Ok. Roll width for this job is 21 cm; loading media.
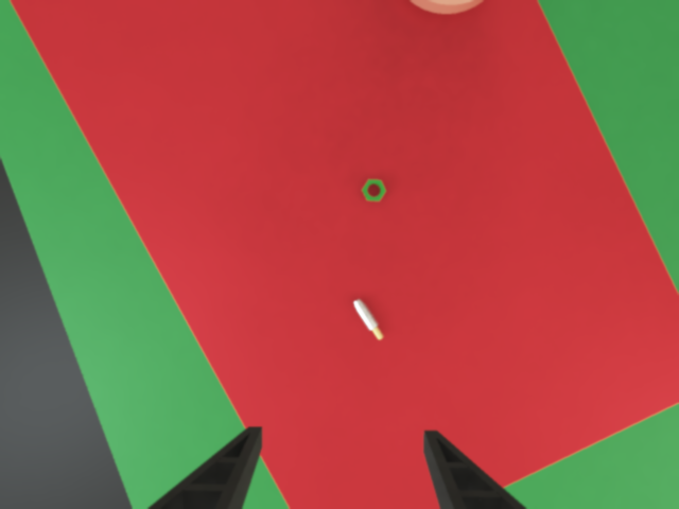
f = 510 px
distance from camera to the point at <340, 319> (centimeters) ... 41.5
